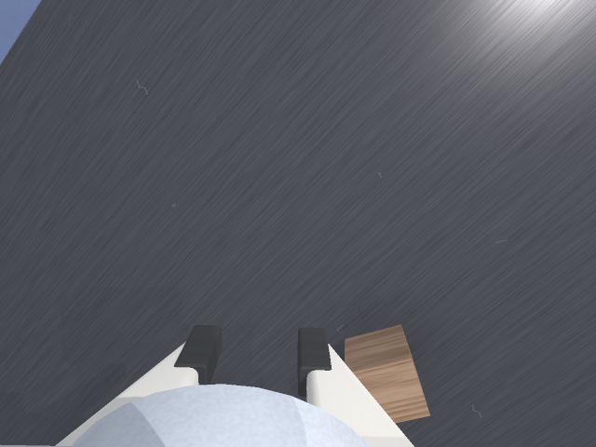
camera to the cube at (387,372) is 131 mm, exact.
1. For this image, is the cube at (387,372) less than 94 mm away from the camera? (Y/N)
N
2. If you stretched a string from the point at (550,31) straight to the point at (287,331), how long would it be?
143 mm
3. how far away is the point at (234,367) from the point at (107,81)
127 mm
